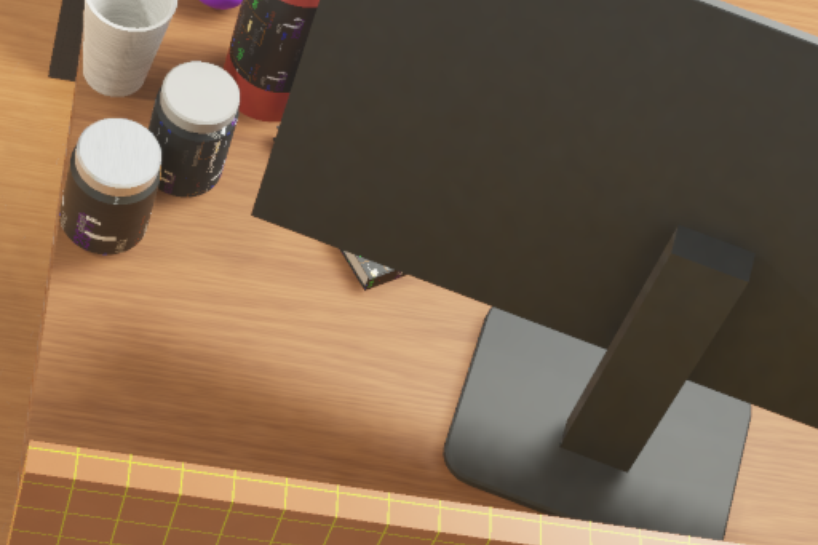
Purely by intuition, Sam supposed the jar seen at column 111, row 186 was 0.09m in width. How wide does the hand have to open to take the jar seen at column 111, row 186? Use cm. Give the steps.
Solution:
Depth ≈ 182.2 cm
Endpoints: (67, 175), (154, 197)
Apparent size = √((154 - 67)² + (197 - 175)²) = 90 px
Focal length ≈ 2460 px
Physical size = depth × apparent size / focal length = 182.2 × 90 / 2460 = 6.7 cm
